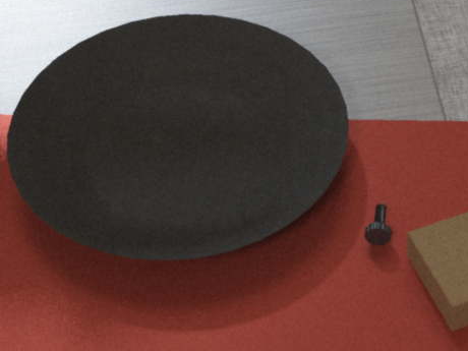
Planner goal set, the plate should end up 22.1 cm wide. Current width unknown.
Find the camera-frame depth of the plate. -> The depth of the plate is 122.2 cm.
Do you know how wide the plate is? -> For the plate, the width is 18.8 cm.
